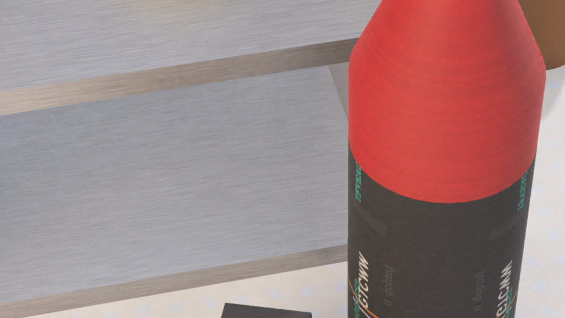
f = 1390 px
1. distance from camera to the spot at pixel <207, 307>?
69.4 centimeters
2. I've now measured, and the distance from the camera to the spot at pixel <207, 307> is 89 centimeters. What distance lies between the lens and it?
89 centimeters
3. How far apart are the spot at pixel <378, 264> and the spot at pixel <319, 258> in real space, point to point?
17.4 centimeters
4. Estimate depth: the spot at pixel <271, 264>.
90.2 centimeters
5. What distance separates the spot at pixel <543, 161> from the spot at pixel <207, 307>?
26.5 centimeters
